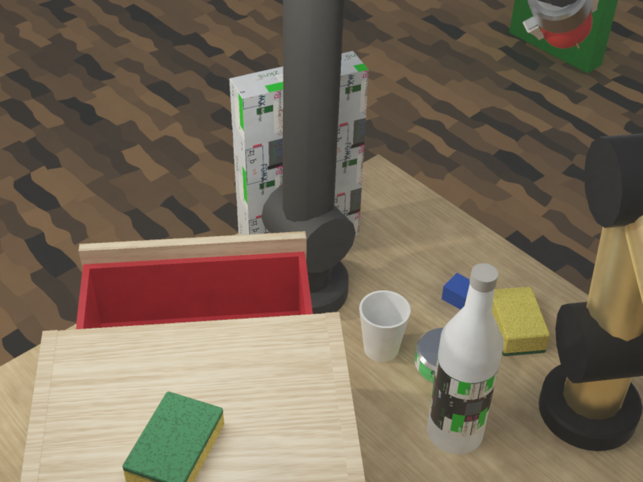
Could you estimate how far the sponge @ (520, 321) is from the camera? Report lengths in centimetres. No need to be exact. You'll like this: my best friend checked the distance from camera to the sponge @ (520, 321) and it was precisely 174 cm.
174
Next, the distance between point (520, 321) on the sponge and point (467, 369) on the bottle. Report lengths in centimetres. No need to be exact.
34
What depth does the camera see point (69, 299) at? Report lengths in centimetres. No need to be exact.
316
